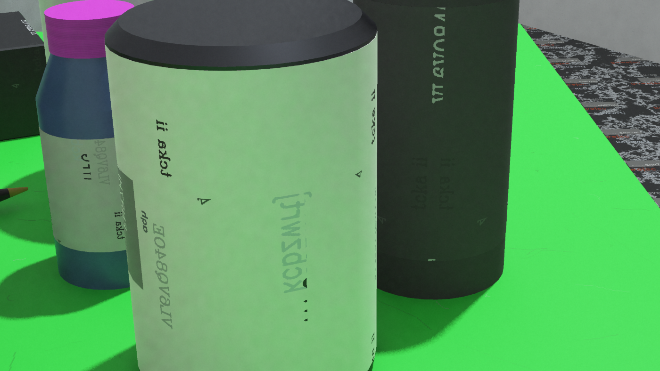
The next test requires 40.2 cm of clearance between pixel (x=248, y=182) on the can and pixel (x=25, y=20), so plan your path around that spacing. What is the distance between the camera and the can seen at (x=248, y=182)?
25.7 cm

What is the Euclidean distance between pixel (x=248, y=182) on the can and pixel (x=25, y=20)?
33.1 cm

